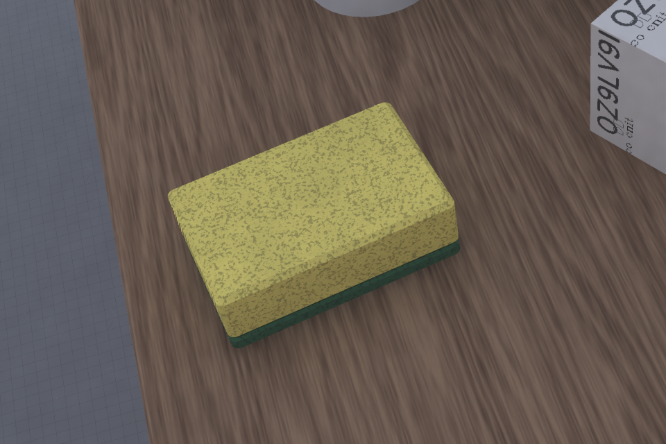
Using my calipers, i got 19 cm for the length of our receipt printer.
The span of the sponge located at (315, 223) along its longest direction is 9 cm.
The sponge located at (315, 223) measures 6 cm across.
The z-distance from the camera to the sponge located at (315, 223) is 43 cm.
